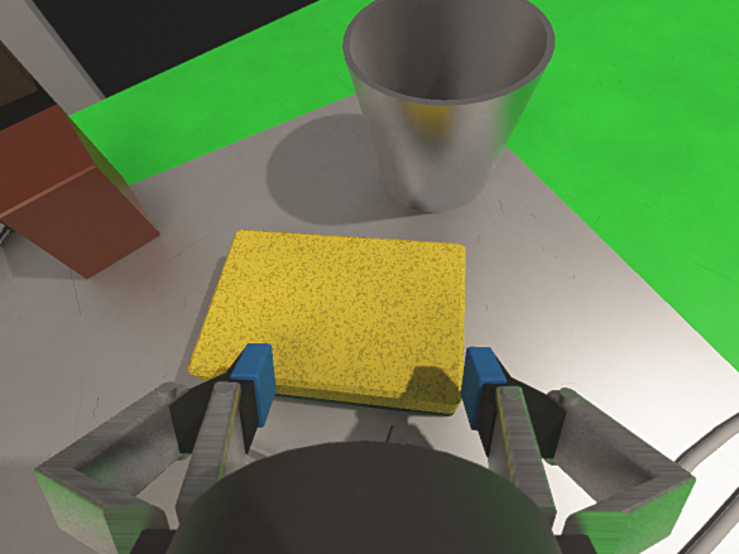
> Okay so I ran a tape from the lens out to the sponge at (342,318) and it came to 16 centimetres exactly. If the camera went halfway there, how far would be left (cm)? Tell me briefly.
That comes to 8 centimetres.
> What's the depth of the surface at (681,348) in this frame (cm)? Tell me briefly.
17.1 centimetres.
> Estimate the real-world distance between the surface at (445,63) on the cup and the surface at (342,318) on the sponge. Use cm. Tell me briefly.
It comes to 14.5 centimetres.
